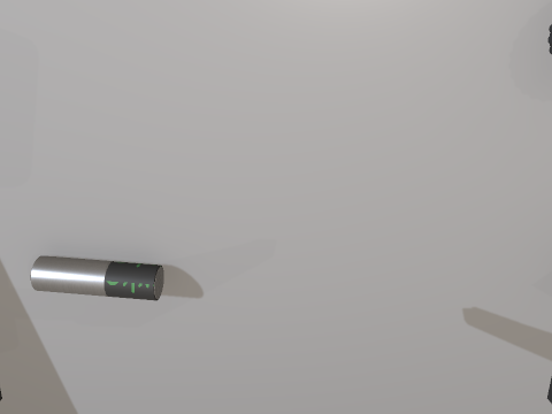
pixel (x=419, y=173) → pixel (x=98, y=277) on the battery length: 13 centimetres
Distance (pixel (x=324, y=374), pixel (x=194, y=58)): 16 centimetres
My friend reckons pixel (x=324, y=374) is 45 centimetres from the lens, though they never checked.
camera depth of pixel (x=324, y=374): 24 centimetres
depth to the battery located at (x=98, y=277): 19 centimetres
